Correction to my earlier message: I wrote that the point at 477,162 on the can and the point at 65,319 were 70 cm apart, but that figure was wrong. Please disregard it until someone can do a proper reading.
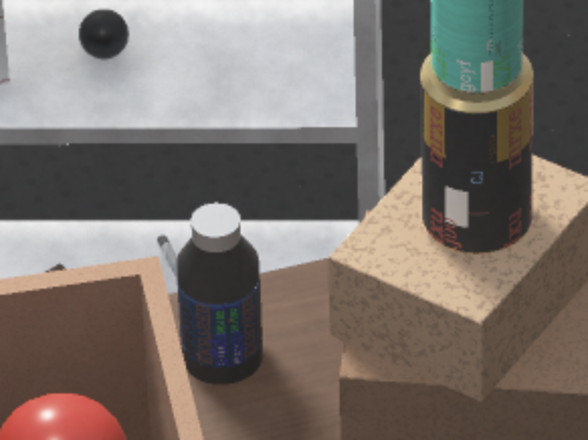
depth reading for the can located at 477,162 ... 314 cm
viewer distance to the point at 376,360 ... 322 cm
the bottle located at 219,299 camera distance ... 327 cm
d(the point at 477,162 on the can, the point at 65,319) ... 26 cm
